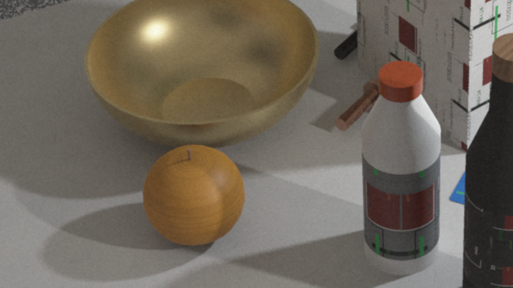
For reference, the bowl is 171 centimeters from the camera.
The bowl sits 171 centimeters from the camera.
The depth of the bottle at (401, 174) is 138 centimeters.
